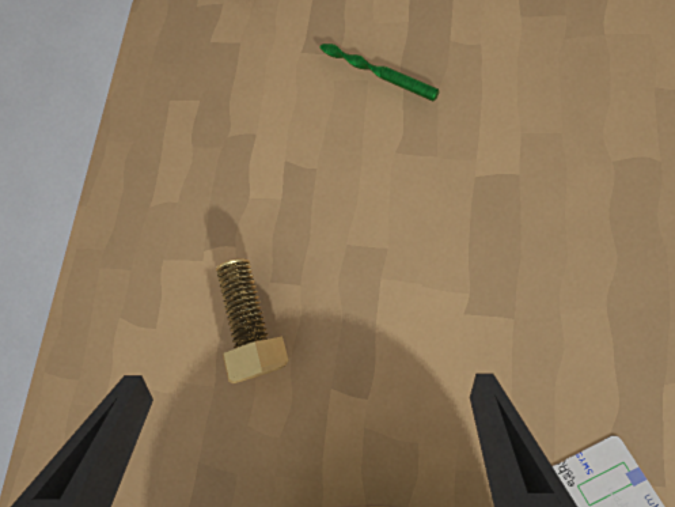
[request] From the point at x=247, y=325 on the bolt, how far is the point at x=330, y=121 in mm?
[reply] 138
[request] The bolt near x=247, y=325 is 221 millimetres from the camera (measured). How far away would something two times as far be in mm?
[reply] 442
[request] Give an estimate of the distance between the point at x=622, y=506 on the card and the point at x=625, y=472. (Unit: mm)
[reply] 14
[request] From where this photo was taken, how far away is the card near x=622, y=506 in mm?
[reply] 183
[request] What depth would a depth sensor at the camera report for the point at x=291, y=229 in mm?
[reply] 251
